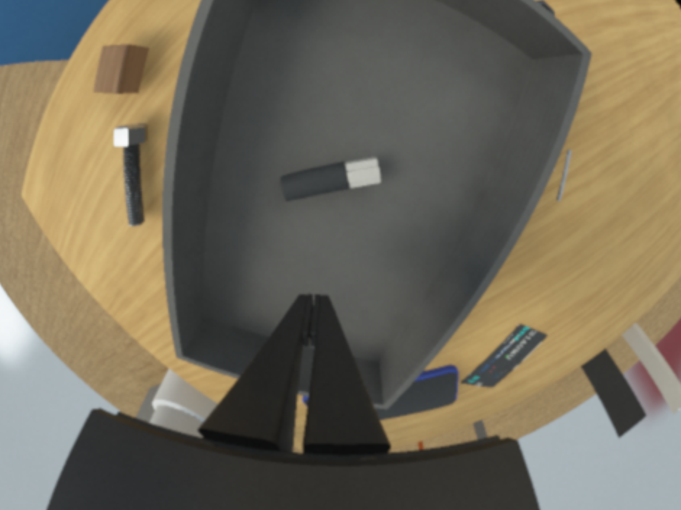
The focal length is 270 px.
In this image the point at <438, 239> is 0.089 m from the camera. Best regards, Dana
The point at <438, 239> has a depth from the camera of 0.089 m.
